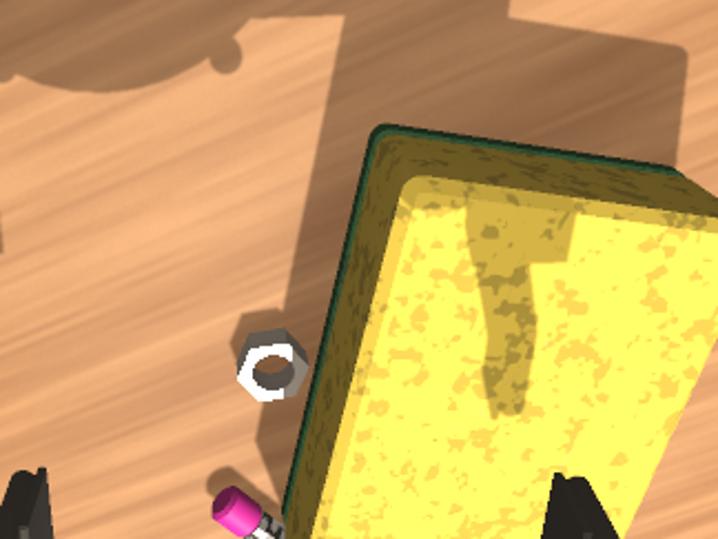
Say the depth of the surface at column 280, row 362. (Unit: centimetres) 18.9 centimeters
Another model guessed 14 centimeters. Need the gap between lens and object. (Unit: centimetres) 18.9 centimeters
